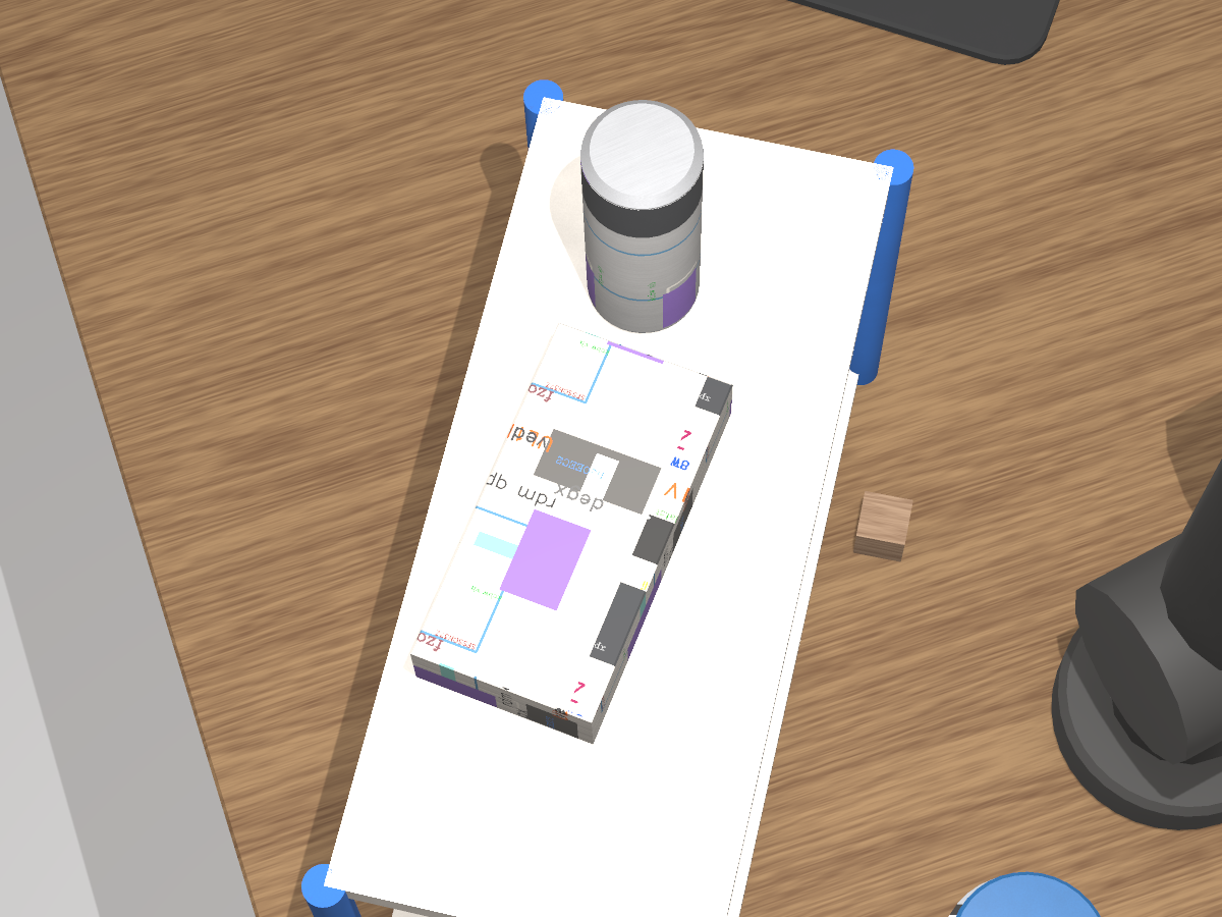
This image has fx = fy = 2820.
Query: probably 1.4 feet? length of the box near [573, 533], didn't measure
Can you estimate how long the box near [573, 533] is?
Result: 0.6 feet.
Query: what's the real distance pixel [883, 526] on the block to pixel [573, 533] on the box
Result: 1 foot.
